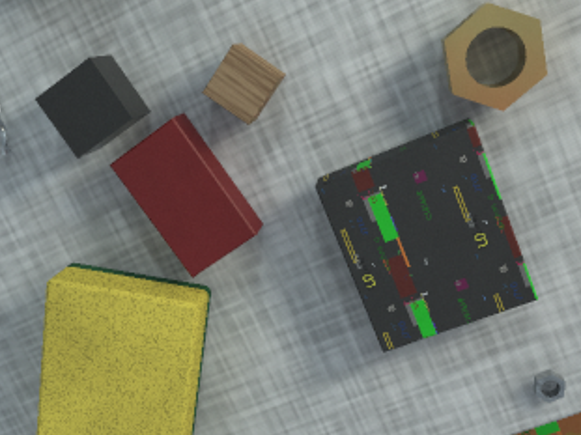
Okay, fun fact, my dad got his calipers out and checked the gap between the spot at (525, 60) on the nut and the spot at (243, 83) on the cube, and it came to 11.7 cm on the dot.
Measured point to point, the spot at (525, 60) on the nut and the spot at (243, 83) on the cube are 11.7 cm apart.
